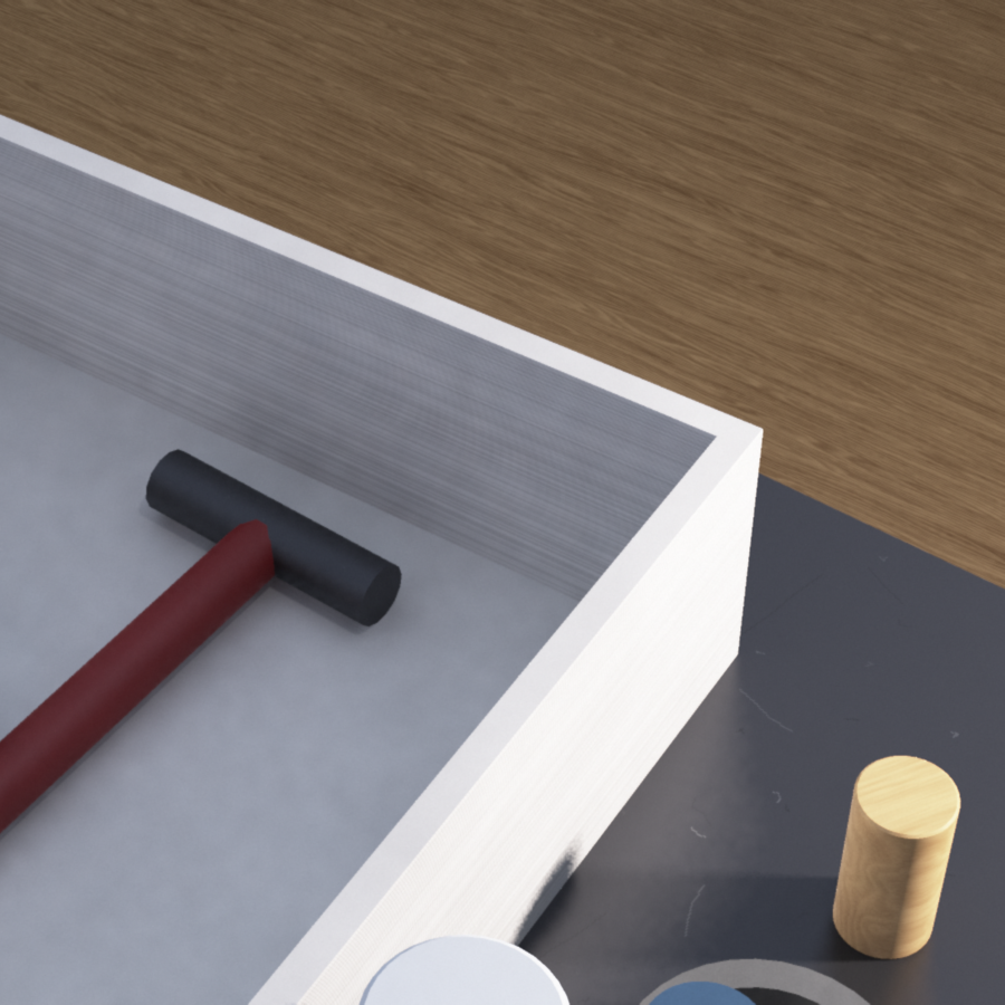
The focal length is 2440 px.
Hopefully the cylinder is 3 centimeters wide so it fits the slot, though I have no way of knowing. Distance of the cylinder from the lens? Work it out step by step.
True size: about 3.3 cm
Edges: (844, 848), (945, 866)
Apparent size = sqrt((945 - 844)^2 + (866 - 848)^2) = 103 px
Depth = focal length * true size / apparent size = 2440 * 3.3 / 103 = 78.2 cm
